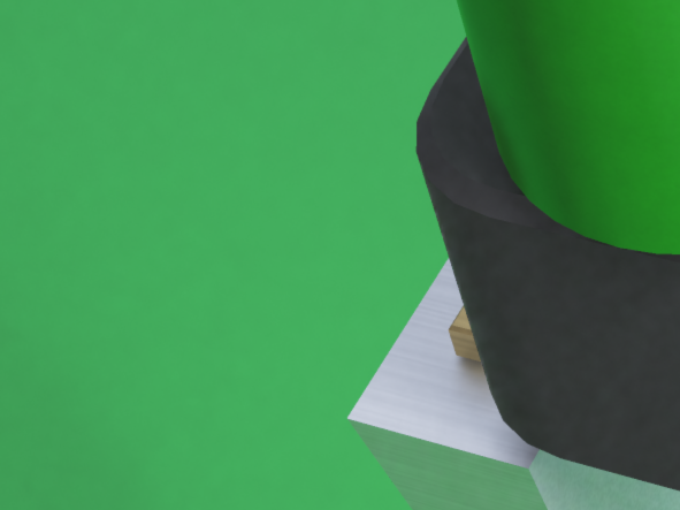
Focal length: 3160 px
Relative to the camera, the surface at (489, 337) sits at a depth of 0.37 meters.
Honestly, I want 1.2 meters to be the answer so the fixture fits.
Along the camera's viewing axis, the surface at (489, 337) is 0.37 meters out.
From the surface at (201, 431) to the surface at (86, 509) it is 0.05 meters.
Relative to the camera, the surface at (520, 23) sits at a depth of 0.31 meters.
